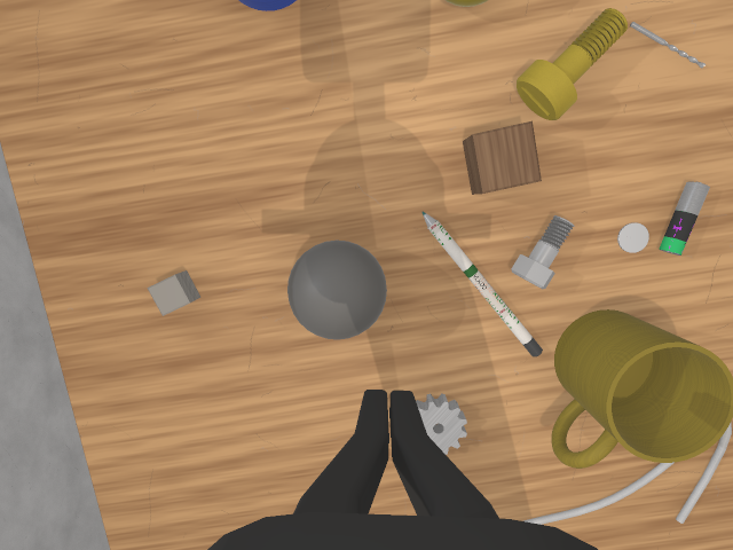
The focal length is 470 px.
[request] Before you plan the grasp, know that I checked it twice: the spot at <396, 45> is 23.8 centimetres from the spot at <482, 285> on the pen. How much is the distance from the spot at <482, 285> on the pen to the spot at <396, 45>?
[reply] That's given as 23.8 centimetres.
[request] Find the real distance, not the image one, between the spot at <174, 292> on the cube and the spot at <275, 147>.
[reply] I get 16.7 centimetres.
